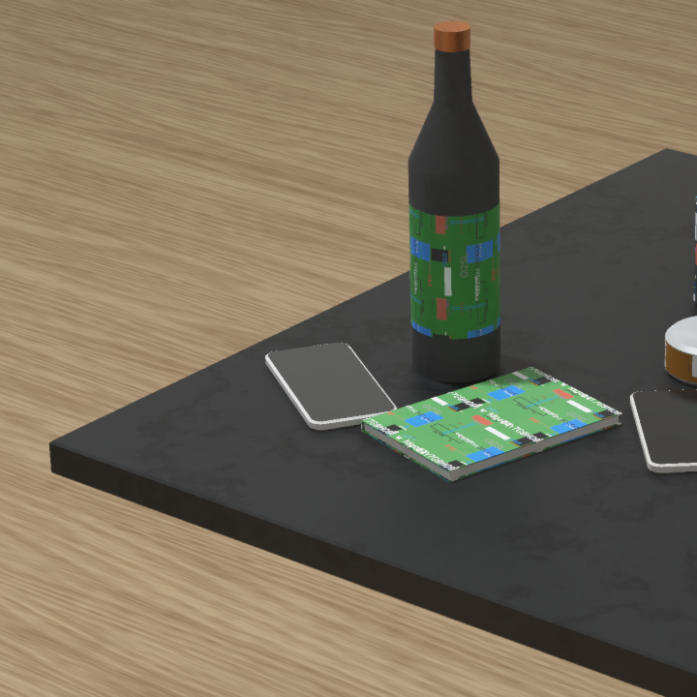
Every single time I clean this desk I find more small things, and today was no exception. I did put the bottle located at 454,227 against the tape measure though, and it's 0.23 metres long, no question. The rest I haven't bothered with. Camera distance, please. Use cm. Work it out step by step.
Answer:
Physical span ≈ 23.0 cm (given)
Endpoints: (451, 21), (456, 381)
Span in pixels = √((456 − 451)² + (381 − 21)²) = 360 px
Focal length ≈ 2790 px
Depth = focal length × physical span ÷ span in pixels = 2790 × 23.0 ÷ 360 = 178.2 cm
